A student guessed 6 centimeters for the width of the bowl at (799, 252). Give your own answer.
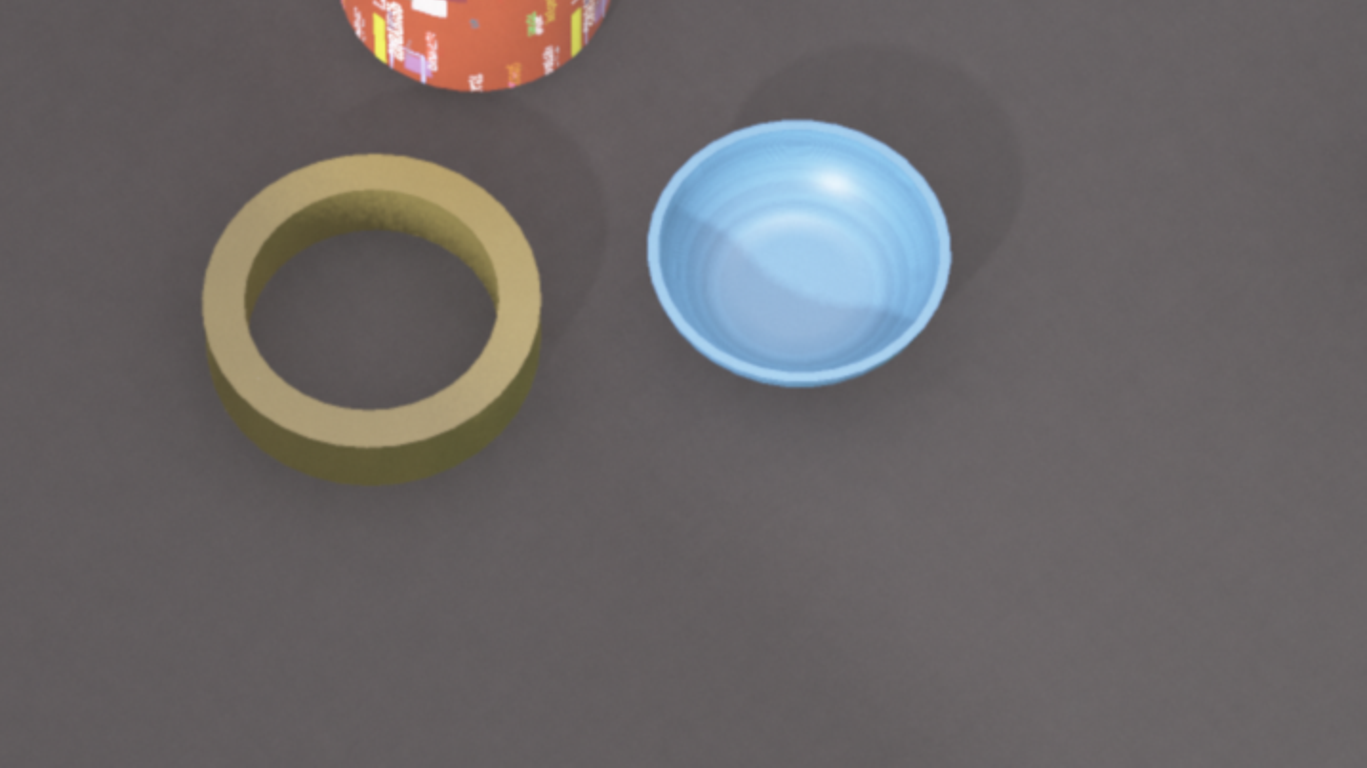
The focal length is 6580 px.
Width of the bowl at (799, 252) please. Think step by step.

Depth ≈ 196.4 cm
Edges: (649, 253), (948, 253)
Apparent span = 948 - 649 = 299 px
Real span = depth × apparent span / focal length = 196.4 × 299 / 6580 = 8.9 cm
